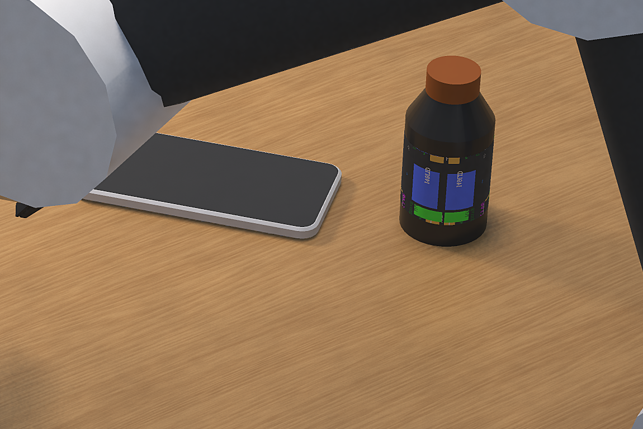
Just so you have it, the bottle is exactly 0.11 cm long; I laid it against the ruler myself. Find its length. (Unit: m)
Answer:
It looks closer to 0.11 m, so I'd double-check that 0.11 cm.
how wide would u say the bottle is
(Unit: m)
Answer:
0.05 m
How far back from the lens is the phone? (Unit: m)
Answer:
1.49 m
